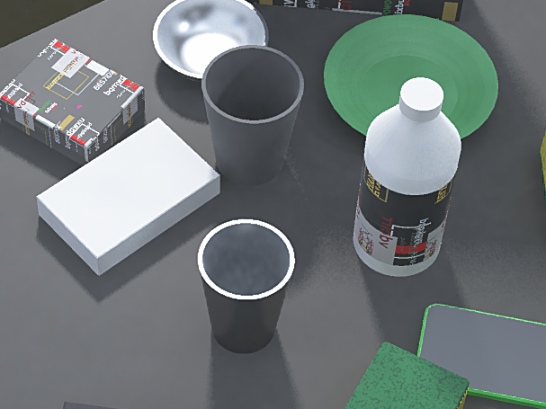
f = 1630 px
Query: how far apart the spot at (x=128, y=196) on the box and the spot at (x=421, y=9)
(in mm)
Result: ~327 mm.
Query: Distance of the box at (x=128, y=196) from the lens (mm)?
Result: ~1271 mm.
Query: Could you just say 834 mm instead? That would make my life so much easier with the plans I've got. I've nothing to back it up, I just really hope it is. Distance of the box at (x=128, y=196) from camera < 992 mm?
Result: No.
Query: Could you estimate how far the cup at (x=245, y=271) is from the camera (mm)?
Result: ~1219 mm.
